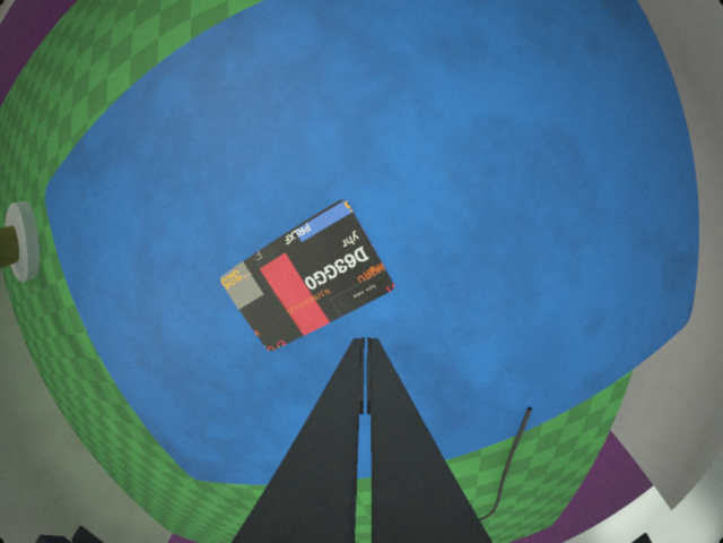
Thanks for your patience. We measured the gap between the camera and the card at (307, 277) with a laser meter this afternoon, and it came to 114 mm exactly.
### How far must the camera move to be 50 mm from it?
64 mm

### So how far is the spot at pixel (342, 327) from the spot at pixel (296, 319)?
Approximately 21 mm

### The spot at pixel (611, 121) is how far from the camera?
Approximately 88 mm

